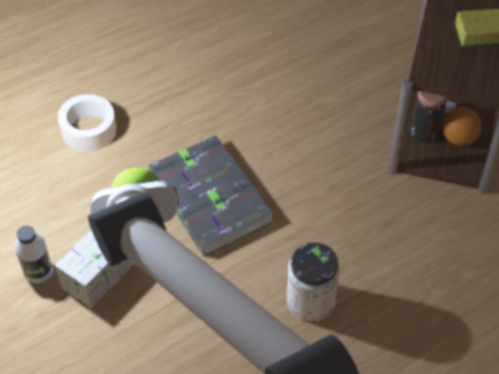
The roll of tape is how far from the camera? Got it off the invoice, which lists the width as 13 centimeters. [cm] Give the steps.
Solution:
Real size ≈ 13.0 cm (given)
Endpoints: (60, 123), (115, 123)
Apparent size = 115 - 60 = 55 px
Focal length ≈ 1040 px
Distance from the camera = focal length × real size / apparent size = 1040 × 13.0 / 55 = 245.8 cm
